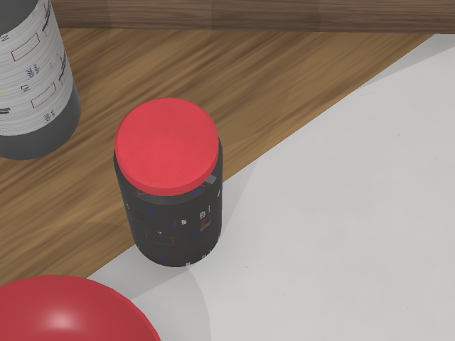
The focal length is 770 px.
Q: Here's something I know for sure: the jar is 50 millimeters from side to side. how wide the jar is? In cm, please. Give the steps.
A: Real size = 5.0 cm (your figure)
No estimate is needed, so the answer is 5.0 cm.
